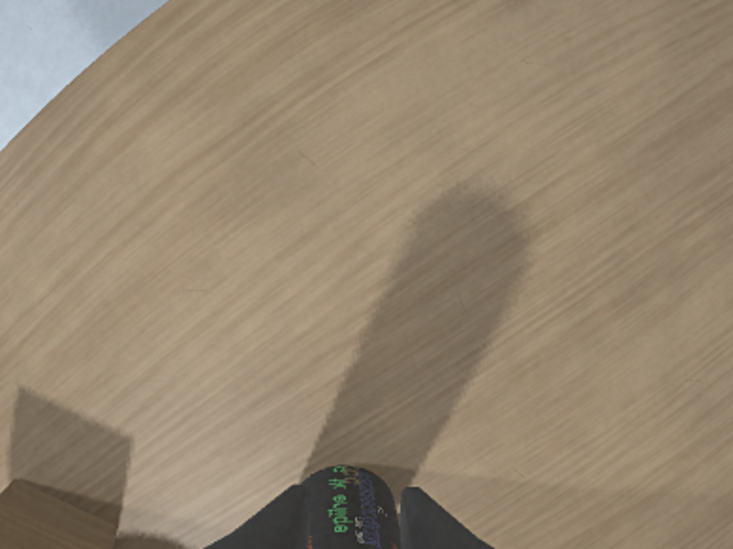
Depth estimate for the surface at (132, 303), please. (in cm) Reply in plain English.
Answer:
The surface at (132, 303) sits about 24.2 centimetres away.
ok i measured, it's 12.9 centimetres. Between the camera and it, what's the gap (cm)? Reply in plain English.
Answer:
Depth: 12.9 centimetres.
